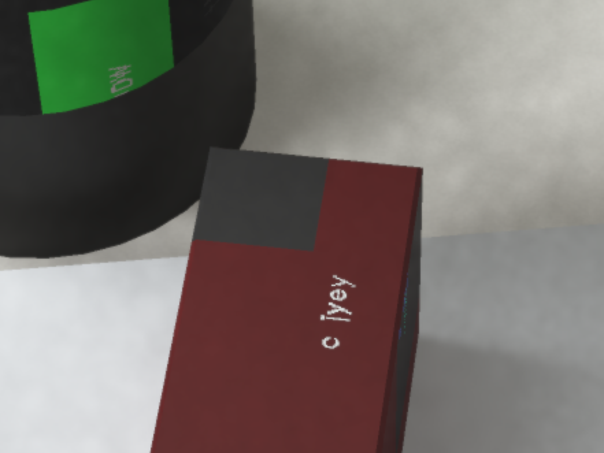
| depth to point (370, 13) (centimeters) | 54.9 |
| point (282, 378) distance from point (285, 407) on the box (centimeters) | 0.5 |
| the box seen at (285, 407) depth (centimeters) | 42.9 |
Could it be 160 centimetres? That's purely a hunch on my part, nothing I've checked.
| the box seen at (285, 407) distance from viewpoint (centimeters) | 42.9 |
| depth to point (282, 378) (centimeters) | 43.2 |
